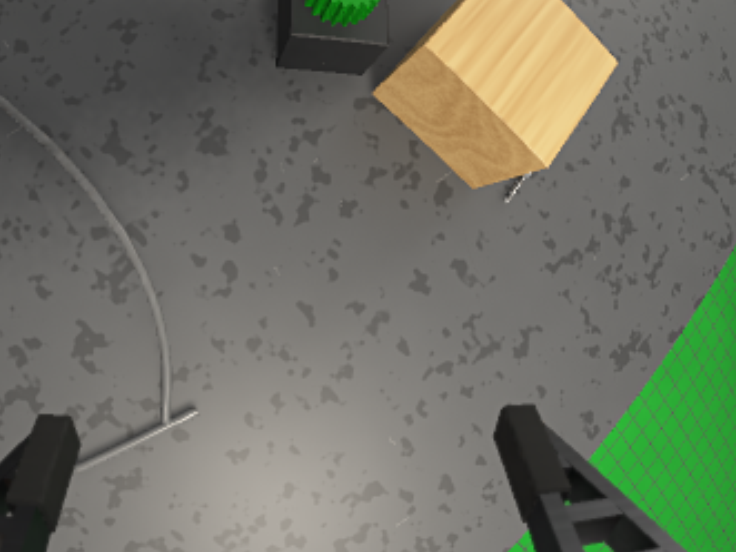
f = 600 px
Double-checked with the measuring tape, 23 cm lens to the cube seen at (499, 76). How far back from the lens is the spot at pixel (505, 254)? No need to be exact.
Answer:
Roughly 31 cm
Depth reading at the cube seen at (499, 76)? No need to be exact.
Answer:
23 cm
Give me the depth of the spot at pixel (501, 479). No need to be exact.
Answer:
Roughly 31 cm
